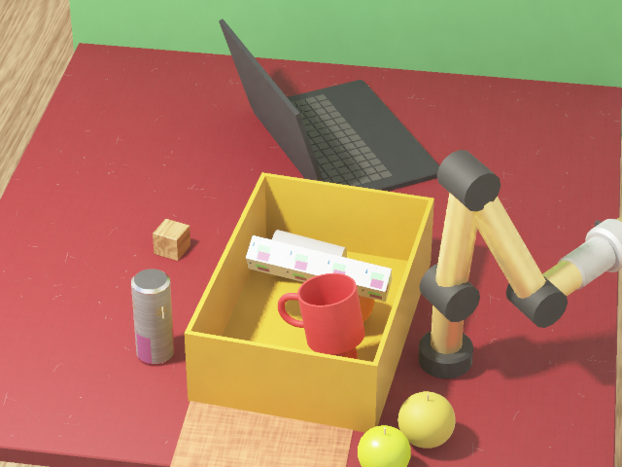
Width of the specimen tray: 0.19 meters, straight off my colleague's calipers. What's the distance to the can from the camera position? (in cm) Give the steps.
Physical size ~ 5.0 cm
Opposite edges: (134, 317), (171, 315)
Apparent size = sqrt((171 - 134)**2 + (317 - 315)**2) = 37 px
Focal length ~ 1740 px
Depth = focal length * physical size / apparent size = 1740 * 5.0 / 37 = 235.1 cm
